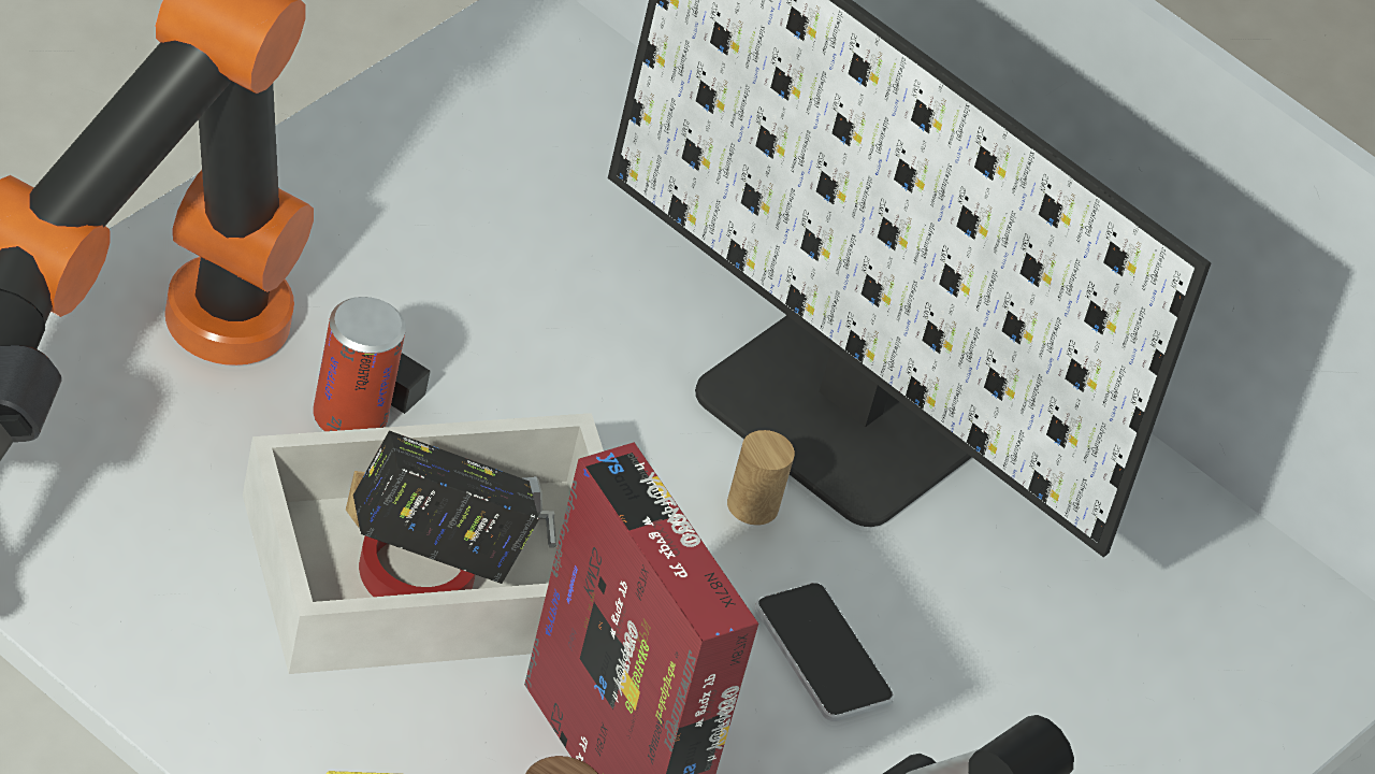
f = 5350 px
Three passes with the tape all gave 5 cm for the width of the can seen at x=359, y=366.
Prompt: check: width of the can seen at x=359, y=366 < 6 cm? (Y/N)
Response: Y

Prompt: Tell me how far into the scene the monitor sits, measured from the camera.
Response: 357 cm

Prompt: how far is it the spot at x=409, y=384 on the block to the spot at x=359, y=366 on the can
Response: 8 cm

